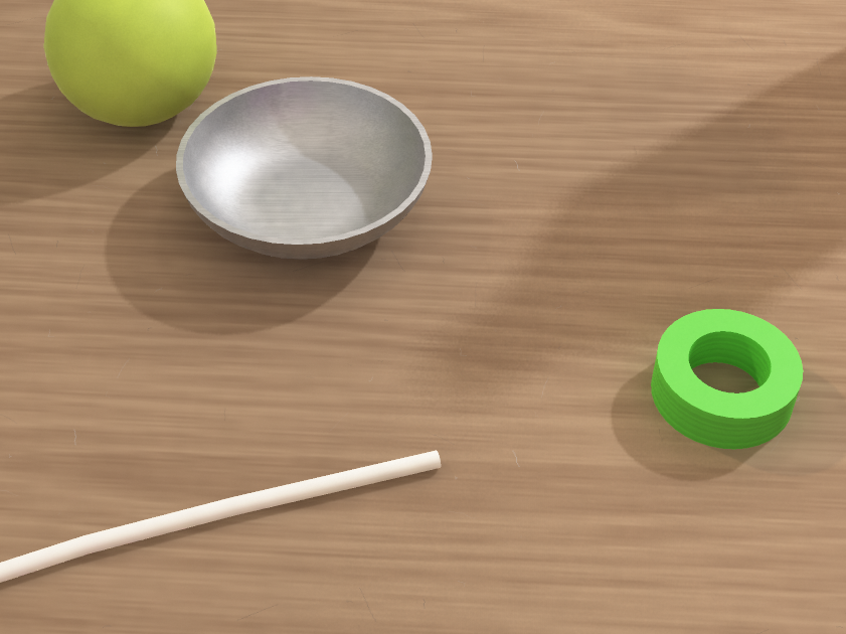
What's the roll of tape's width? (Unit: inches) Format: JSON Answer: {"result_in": 2.1}
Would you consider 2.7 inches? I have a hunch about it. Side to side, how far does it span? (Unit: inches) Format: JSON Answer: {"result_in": 2.1}
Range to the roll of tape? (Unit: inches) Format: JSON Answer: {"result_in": 20.7}
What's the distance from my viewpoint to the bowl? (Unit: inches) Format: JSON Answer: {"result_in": 25.3}
